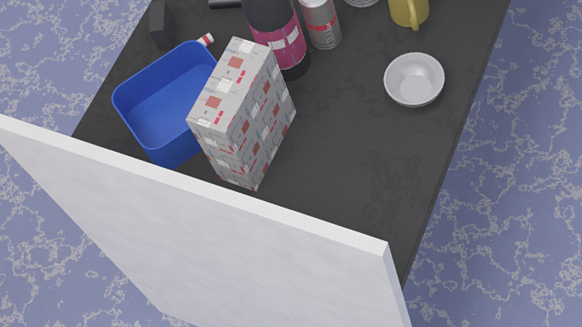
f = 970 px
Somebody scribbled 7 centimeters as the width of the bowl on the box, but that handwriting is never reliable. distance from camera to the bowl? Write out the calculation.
Real span ~ 9.6 cm
Opposite edges: (384, 79), (444, 79)
Span in pixels = 444 - 384 = 60 px
Depth = focal length * real span / span in pixels = 970 * 9.6 / 60 = 155.2 cm
